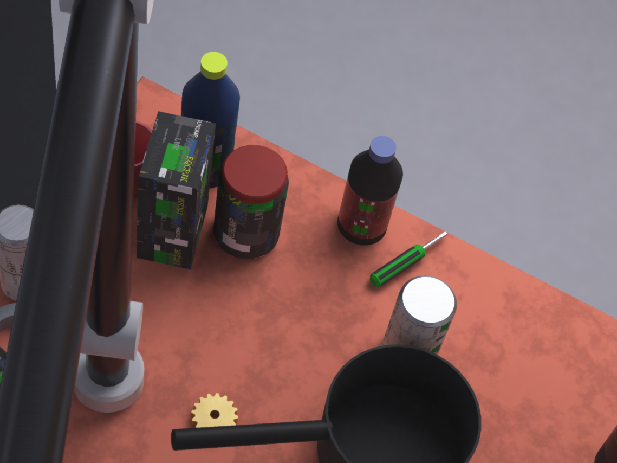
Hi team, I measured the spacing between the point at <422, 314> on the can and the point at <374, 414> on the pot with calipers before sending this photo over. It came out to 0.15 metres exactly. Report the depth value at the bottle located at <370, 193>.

1.73 metres.

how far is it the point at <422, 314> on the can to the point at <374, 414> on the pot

0.15 metres.

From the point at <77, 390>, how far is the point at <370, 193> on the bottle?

0.43 metres.

